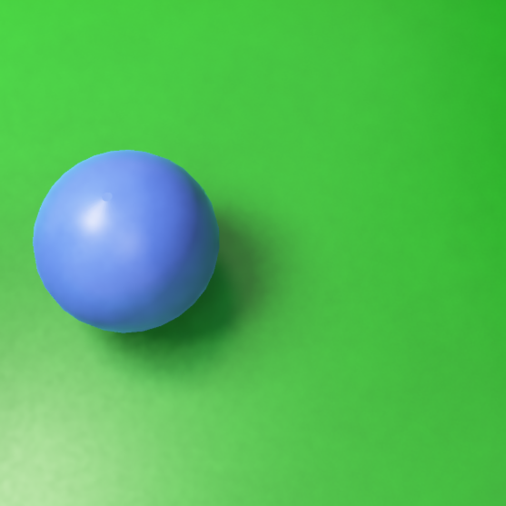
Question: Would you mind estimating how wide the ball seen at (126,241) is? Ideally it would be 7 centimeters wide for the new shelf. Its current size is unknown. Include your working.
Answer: Depth ≈ 26.6 cm
Edge pixels: (39, 212), (213, 270)
Apparent size = √((213 - 39)² + (270 - 212)²) = 183 px
Focal length ≈ 890 px
Actual size = depth · apparent size / focal length = 26.6 · 183 / 890 = 5.5 cm
